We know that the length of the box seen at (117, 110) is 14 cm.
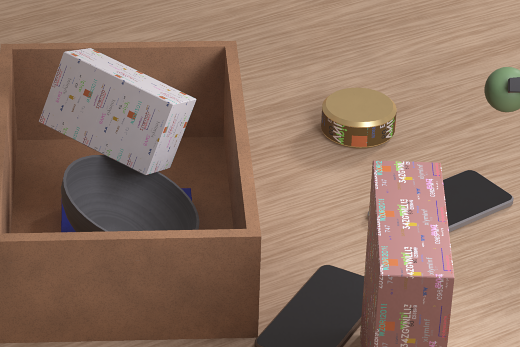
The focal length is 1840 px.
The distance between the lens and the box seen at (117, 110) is 181 cm.
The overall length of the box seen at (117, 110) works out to 14 cm.
